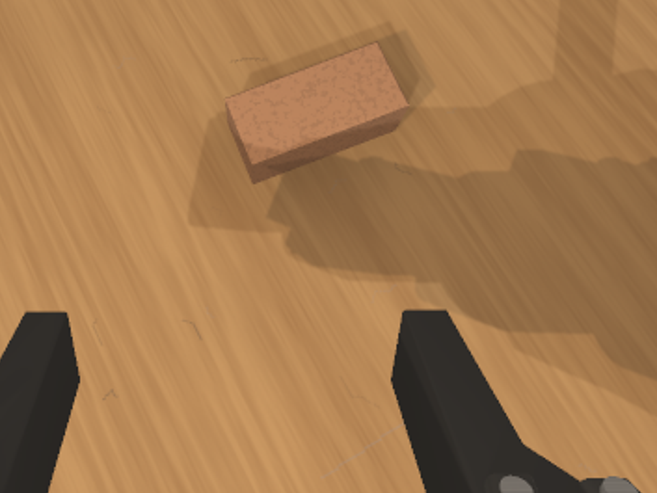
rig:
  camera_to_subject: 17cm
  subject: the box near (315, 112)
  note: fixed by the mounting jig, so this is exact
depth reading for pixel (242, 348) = 17.4cm
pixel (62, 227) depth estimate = 17.4cm
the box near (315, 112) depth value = 17cm
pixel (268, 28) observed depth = 19.6cm
